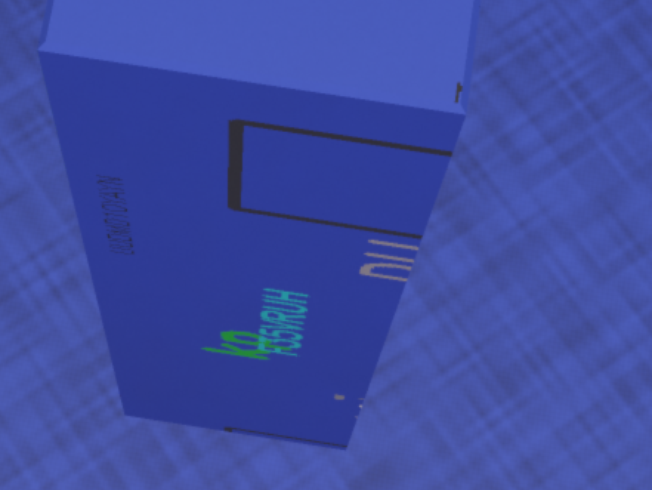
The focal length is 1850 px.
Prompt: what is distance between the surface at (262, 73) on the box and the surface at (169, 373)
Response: approximately 0.142 m

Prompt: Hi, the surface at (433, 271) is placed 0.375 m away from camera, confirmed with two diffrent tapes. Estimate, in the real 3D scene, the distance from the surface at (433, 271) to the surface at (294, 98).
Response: approximately 0.189 m

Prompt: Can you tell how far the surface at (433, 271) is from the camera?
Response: 0.375 m

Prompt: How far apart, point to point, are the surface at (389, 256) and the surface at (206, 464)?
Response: approximately 0.135 m

